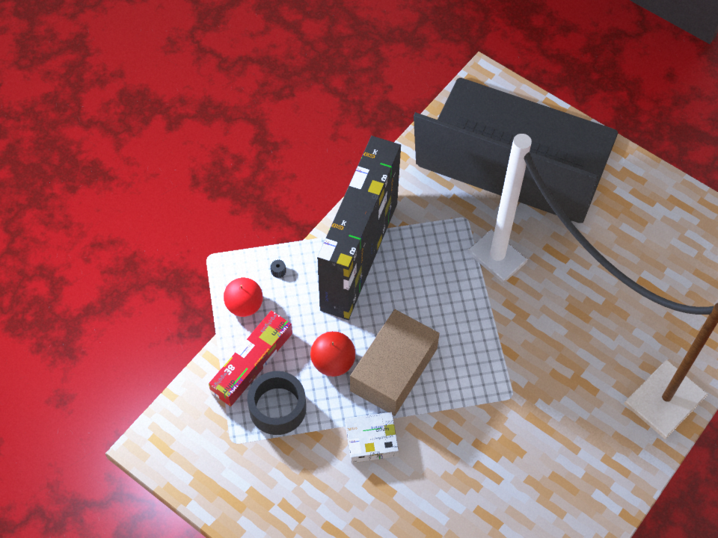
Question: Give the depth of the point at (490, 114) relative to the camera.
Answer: Roughly 7.9ft.

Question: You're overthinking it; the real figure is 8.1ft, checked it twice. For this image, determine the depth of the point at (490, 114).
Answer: 8.1ft.

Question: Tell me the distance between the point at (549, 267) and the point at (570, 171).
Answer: Roughly 0.8ft.

